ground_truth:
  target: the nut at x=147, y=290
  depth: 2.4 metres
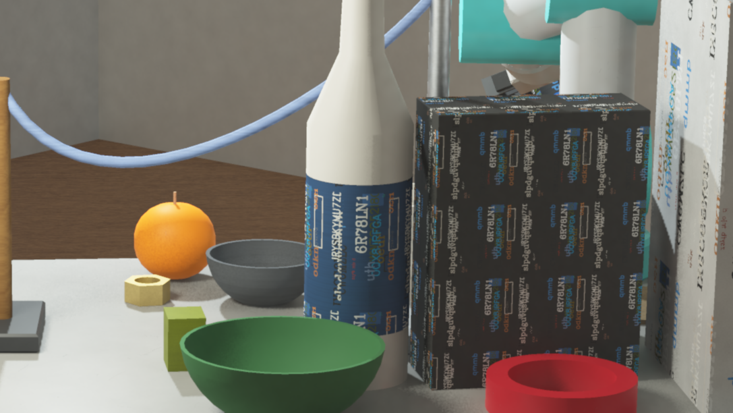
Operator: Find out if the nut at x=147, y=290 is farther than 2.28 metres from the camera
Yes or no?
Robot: yes
